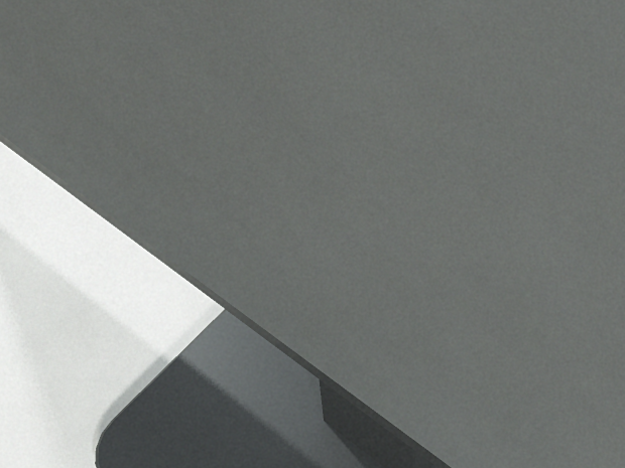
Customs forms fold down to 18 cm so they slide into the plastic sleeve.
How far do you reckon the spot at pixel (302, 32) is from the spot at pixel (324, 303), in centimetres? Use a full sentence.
The straight-line distance between the spot at pixel (302, 32) and the spot at pixel (324, 303) is 13.5 centimeters.

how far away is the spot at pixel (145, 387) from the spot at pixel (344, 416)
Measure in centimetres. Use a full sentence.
As the crow flies, the spot at pixel (344, 416) to the spot at pixel (145, 387) is 10.7 centimeters.

